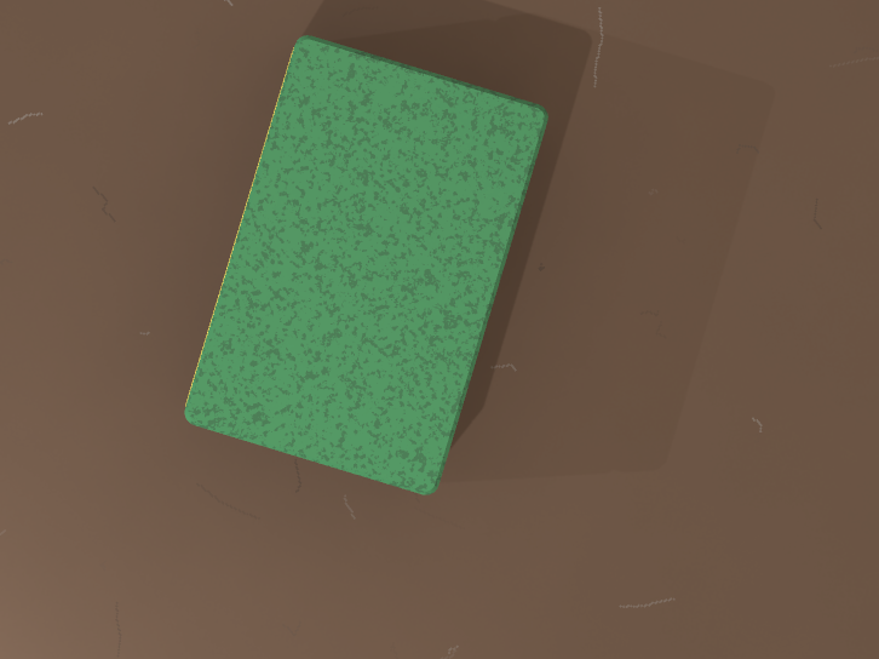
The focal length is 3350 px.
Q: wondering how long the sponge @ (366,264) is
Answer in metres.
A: 0.095 m
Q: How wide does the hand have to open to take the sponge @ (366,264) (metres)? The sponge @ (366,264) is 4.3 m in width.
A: It looks closer to 0.062 m, so I'd double-check that 4.3 m.
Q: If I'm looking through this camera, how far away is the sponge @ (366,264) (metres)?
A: 0.782 m
